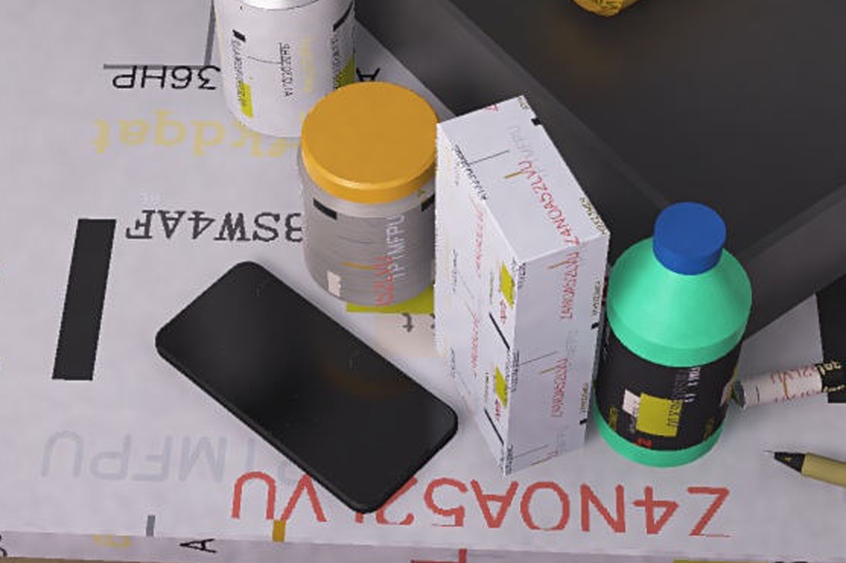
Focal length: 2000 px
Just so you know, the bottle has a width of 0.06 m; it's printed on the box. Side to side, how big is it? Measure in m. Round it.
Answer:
0.06 m
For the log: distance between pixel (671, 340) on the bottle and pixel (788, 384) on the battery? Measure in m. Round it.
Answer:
0.12 m
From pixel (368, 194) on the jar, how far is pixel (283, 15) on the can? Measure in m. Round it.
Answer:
0.12 m
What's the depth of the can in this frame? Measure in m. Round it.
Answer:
1 m
